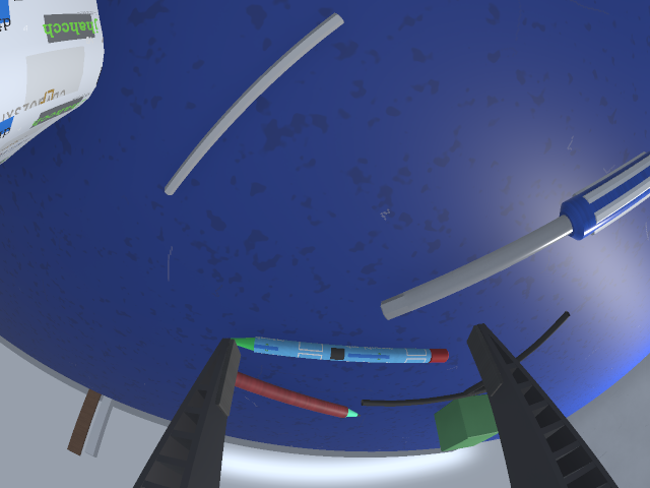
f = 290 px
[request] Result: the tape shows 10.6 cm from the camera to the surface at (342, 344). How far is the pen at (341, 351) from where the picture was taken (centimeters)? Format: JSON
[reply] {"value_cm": 10.2}
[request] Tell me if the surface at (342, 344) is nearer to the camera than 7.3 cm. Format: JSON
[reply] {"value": false}
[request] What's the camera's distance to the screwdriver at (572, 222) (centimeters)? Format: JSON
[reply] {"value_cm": 6.1}
